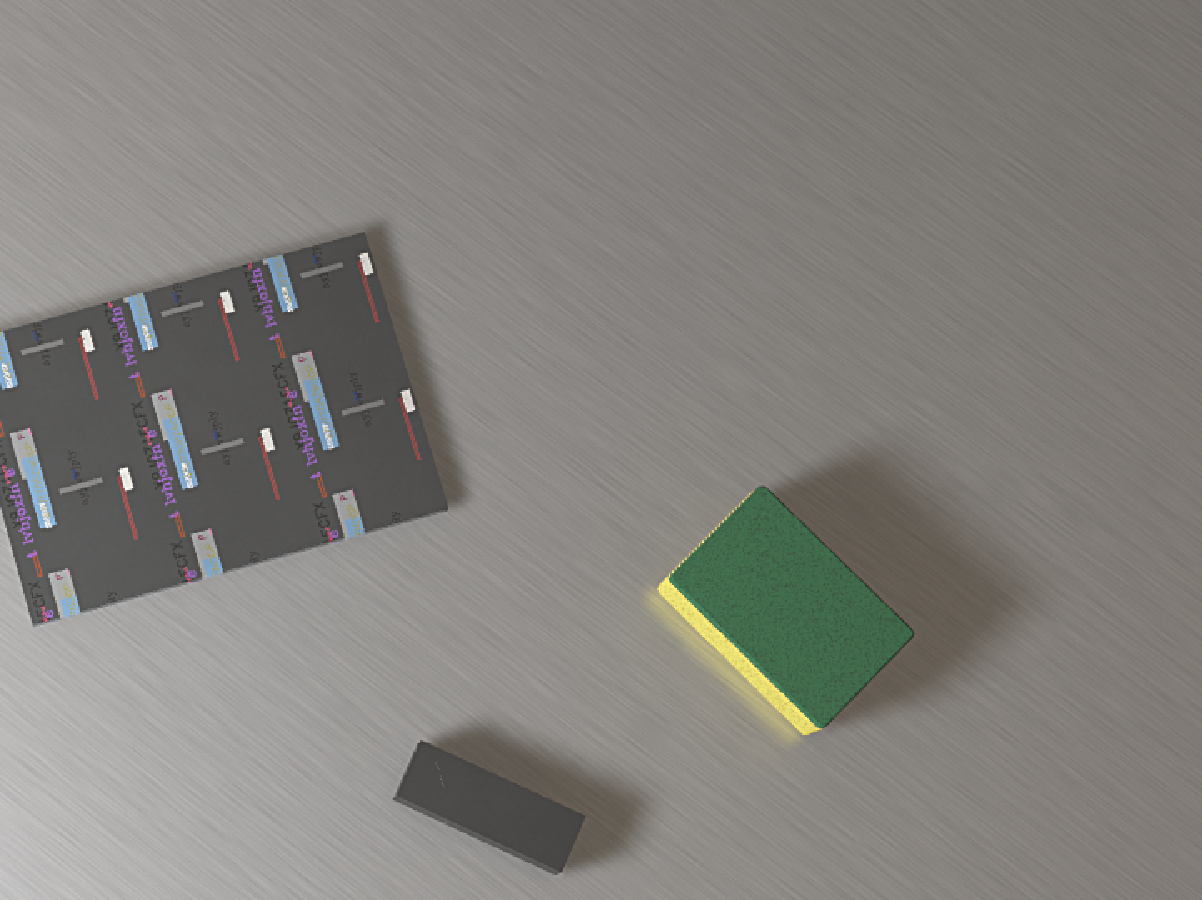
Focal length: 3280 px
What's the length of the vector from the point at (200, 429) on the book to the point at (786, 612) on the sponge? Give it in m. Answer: 0.3 m
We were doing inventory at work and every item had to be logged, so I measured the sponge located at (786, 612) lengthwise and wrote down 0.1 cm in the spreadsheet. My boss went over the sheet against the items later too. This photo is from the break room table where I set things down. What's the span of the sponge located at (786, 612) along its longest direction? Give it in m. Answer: It looks closer to 0.1 m, so I'd double-check that 0.1 cm.
